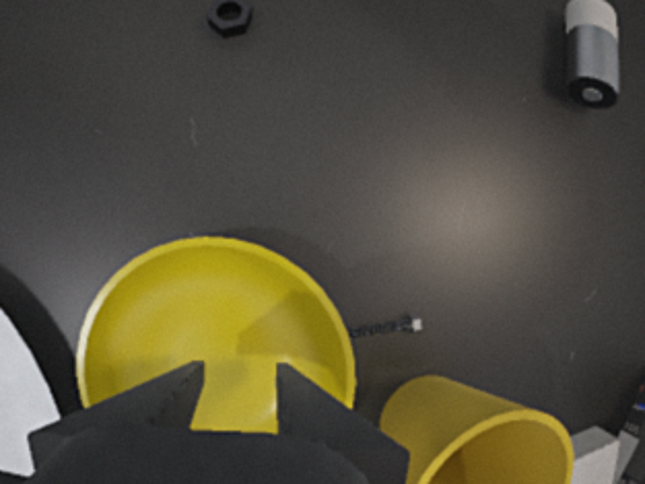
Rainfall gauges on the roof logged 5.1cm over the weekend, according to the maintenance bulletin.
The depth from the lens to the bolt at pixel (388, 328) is 17.9cm.
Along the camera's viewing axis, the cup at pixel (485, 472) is 15.3cm out.
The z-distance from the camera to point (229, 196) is 17.9cm.
